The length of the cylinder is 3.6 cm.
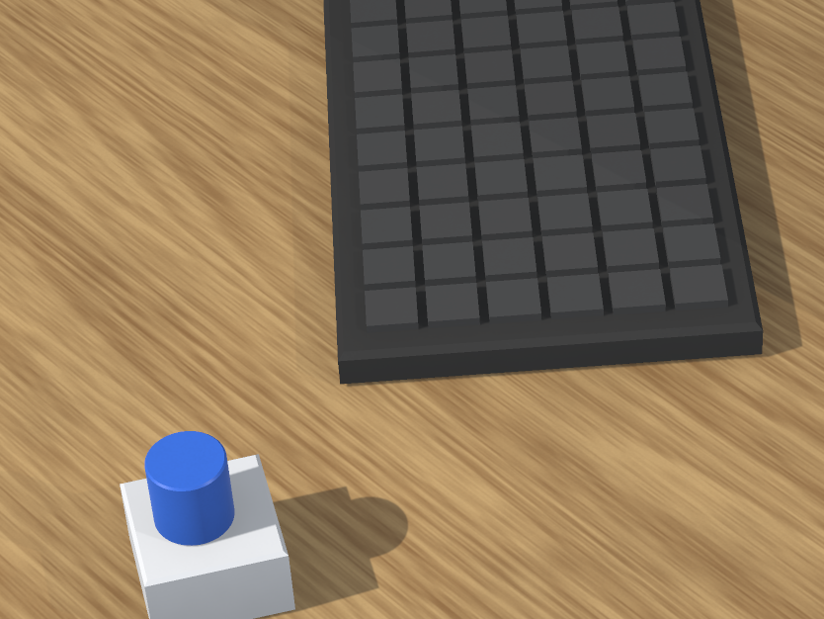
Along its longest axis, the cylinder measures 3.6 cm.
